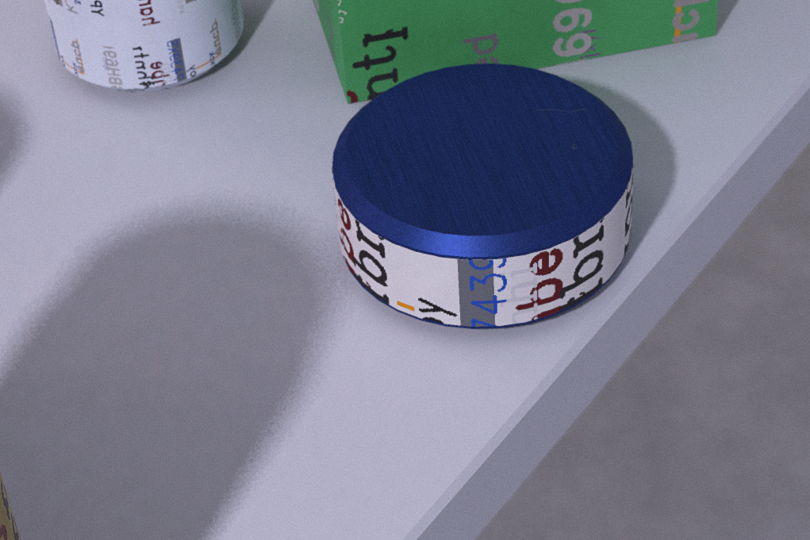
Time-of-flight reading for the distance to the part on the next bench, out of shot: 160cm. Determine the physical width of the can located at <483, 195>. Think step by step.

Distance from the camera ≈ 51.0 cm
Edge pixels: (335, 196), (631, 196)
Size in pixels = 631 - 335 = 296 px
Focal length ≈ 1830 px
True size = distance from the camera * size in pixels / focal length = 51.0 * 296 / 1830 = 8.2 cm
